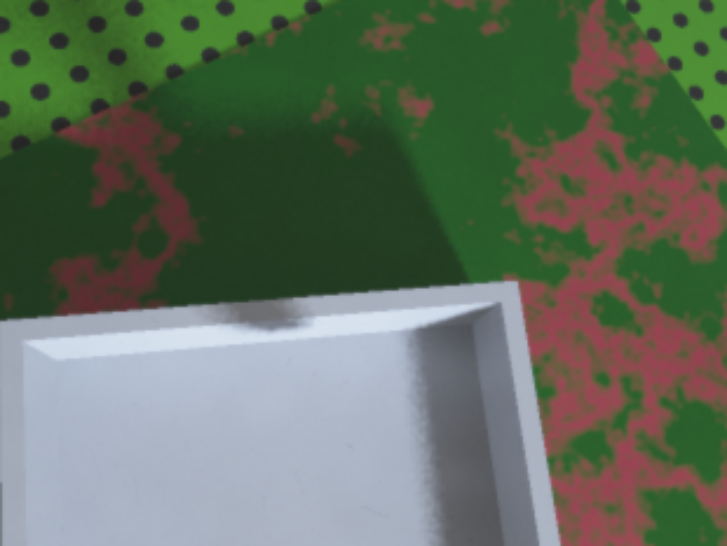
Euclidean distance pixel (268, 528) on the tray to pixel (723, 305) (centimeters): 13.9
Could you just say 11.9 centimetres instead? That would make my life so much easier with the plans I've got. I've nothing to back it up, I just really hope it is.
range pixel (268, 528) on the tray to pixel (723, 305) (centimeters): 13.9
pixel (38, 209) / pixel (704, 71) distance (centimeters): 19.7
